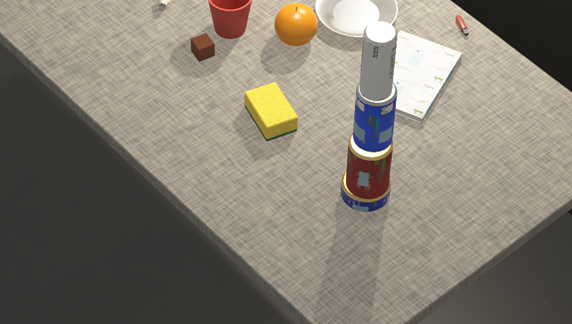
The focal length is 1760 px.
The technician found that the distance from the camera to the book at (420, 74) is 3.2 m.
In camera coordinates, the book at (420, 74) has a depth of 3.2 m.
